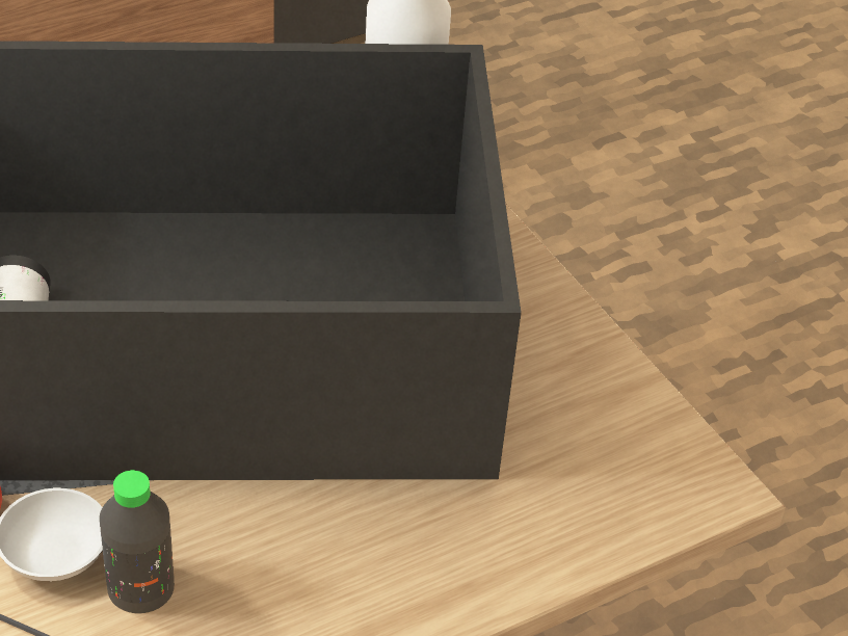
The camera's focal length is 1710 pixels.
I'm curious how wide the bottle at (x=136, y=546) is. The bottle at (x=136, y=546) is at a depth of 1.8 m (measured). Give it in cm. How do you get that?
Depth = 180.0 cm (from the question)
Edge pixels: (102, 545), (171, 538)
Apparent size = sqrt((171 - 102)^2 + (545 - 538)^2) = 69 px
Physical size = depth * apparent size / focal length = 180.0 * 69 / 1710 = 7.3 cm
